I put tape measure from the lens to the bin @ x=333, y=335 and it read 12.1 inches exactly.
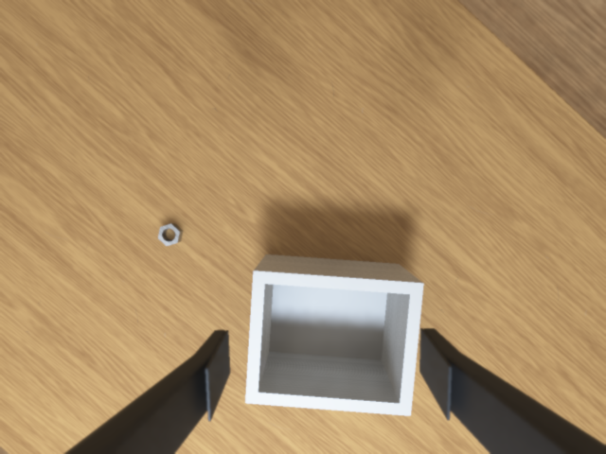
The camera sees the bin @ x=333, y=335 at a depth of 12.1 inches.
